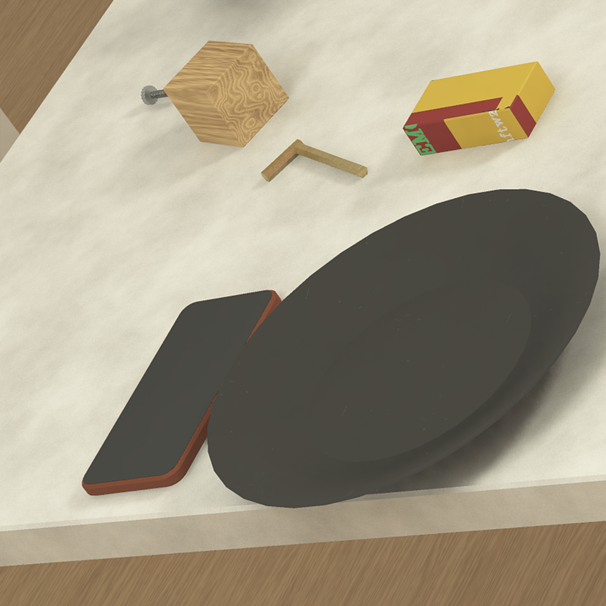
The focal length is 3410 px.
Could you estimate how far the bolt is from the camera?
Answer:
around 2.1 m
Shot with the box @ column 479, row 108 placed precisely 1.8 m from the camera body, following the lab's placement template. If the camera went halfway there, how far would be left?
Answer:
0.9 m
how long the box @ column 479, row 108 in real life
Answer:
around 0.08 m
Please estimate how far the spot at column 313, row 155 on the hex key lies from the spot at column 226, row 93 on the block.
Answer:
around 0.08 m
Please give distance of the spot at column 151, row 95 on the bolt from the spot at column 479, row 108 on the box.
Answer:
around 0.32 m
